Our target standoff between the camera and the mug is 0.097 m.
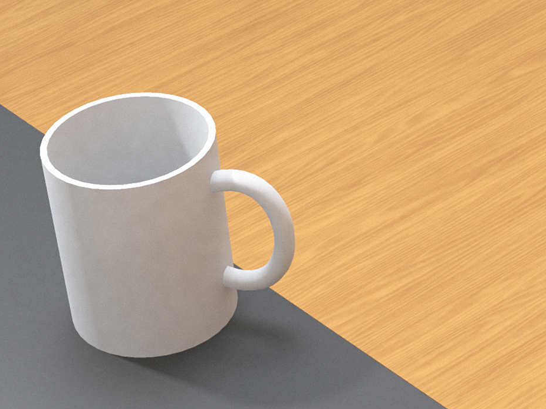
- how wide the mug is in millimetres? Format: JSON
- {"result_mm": 109}
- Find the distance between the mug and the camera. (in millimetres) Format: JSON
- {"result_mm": 894}
